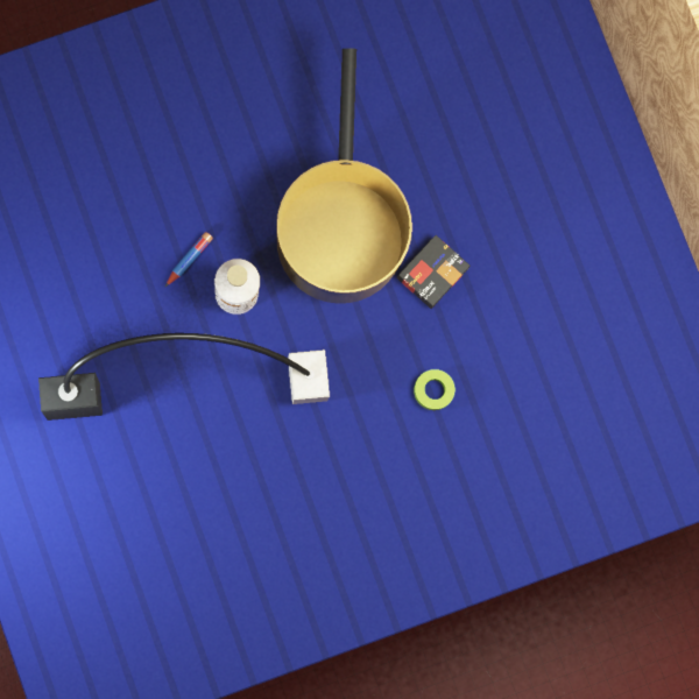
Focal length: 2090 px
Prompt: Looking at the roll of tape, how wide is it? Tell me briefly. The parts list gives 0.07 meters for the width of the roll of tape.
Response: It's 0.07 meters.

